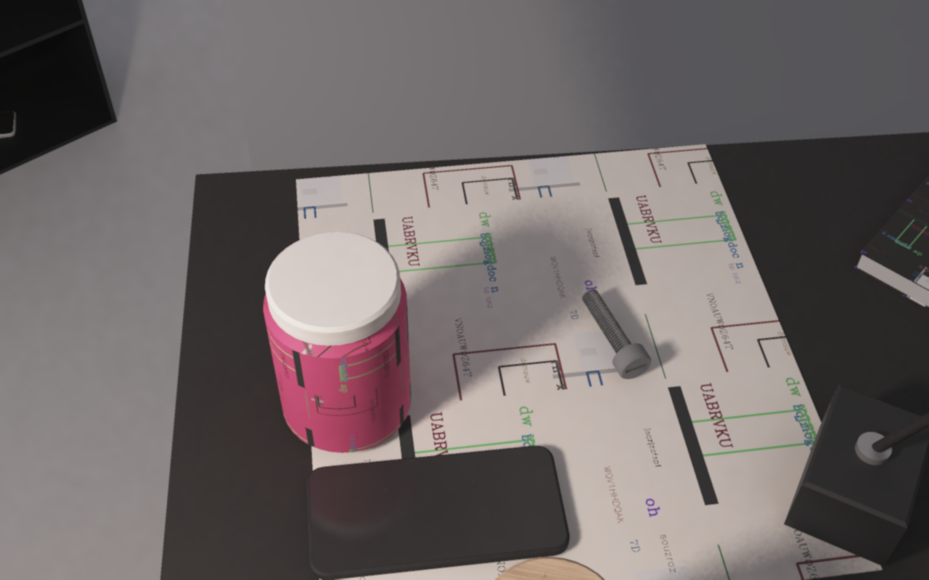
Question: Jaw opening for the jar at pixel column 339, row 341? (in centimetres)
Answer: 7.7 cm

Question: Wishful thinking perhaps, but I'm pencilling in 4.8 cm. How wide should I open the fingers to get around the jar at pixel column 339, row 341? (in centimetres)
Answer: 7.7 cm

